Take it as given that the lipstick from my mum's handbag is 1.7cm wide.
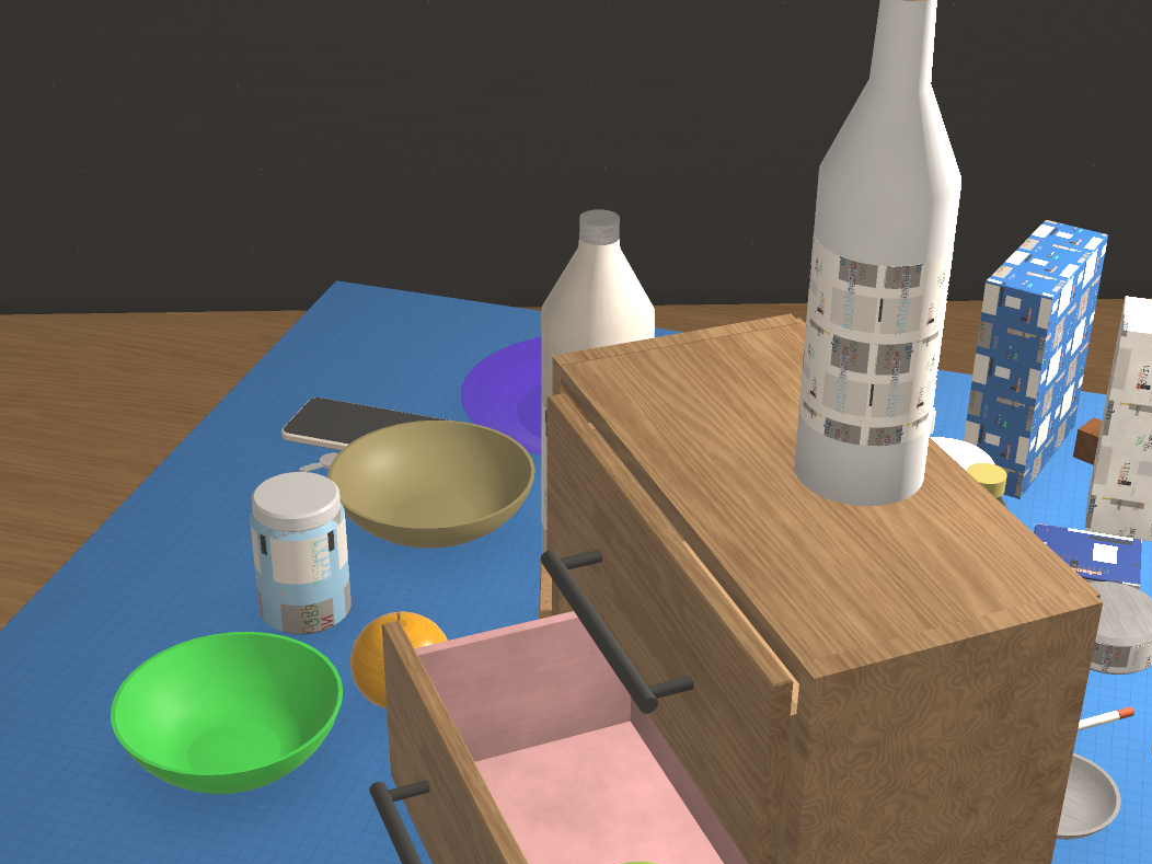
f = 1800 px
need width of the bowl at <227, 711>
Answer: About 15cm.
